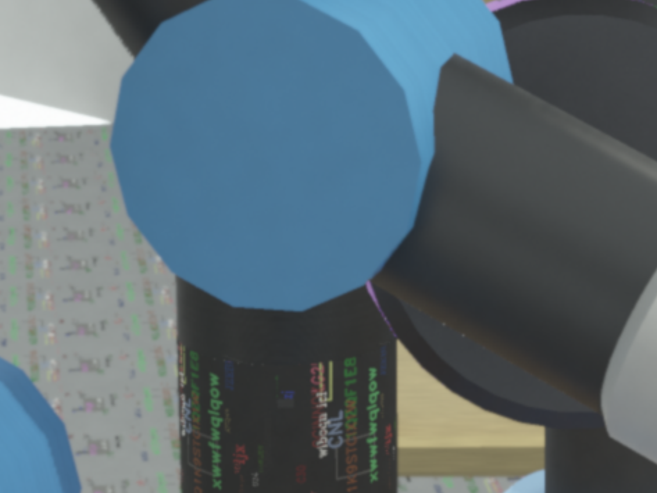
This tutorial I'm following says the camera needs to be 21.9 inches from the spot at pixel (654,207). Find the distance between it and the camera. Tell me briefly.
The distance between the lens and the spot at pixel (654,207) is 19.3 inches.
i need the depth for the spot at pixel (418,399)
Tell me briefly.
The distance between the lens and the spot at pixel (418,399) is 85.1 inches.
